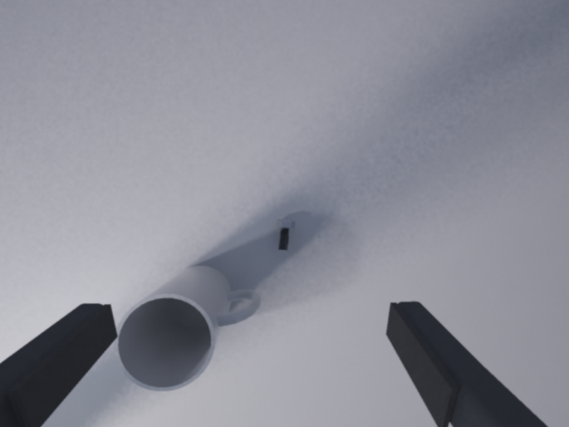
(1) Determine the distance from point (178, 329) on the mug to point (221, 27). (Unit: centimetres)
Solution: around 34.8 centimeters
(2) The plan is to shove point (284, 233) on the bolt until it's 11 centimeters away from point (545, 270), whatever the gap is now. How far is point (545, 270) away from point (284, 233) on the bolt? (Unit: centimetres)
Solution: around 35.5 centimeters
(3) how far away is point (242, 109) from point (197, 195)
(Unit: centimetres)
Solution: around 11.5 centimeters
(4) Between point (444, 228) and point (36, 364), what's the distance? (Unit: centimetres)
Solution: around 36.7 centimeters
